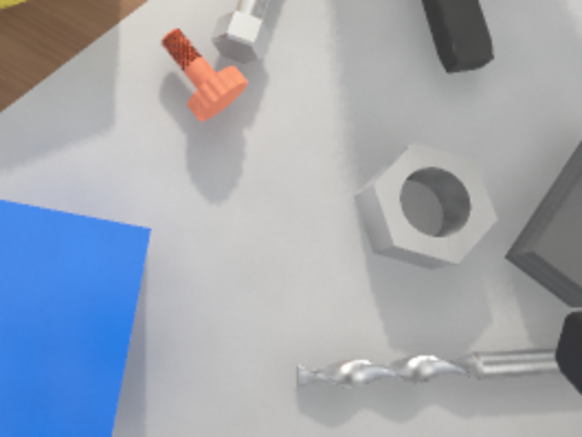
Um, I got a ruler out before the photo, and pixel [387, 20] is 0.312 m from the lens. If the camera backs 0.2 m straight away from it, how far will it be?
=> That comes to 0.512 m.
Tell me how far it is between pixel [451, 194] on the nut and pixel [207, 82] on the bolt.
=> The straight-line distance between pixel [451, 194] on the nut and pixel [207, 82] on the bolt is 0.114 m.
